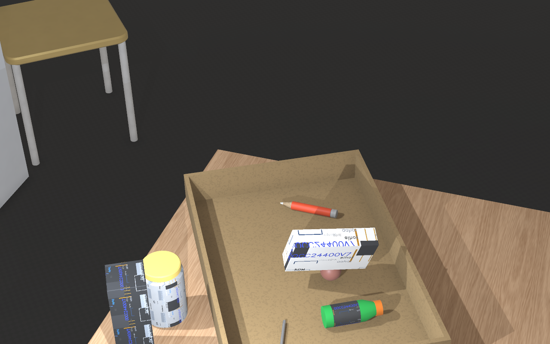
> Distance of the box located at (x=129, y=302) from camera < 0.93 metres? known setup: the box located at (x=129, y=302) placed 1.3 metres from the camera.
no
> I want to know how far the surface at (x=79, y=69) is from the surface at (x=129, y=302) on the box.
approx. 2 metres
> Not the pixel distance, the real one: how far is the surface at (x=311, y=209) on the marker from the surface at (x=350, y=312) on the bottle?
approx. 0.26 metres
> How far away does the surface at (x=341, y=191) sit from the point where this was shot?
approx. 1.68 metres
